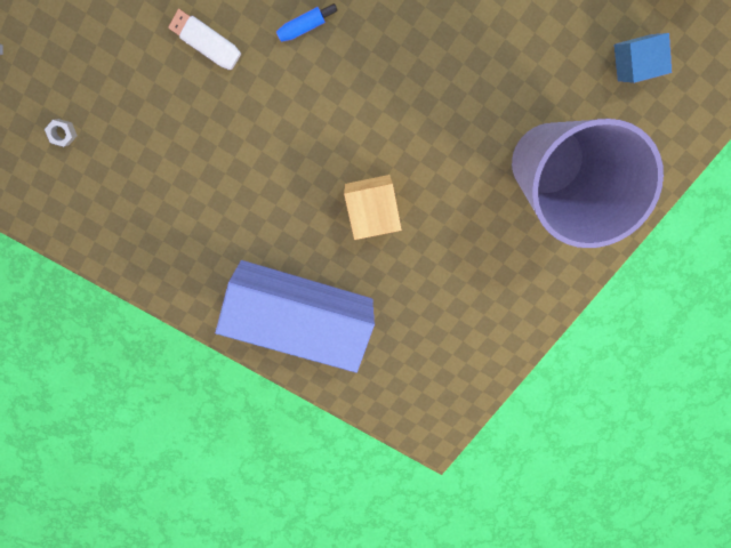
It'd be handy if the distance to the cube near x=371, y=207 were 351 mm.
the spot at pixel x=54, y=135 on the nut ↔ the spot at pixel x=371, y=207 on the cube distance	227 mm.
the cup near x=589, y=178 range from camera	406 mm.
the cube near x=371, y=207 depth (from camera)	398 mm.
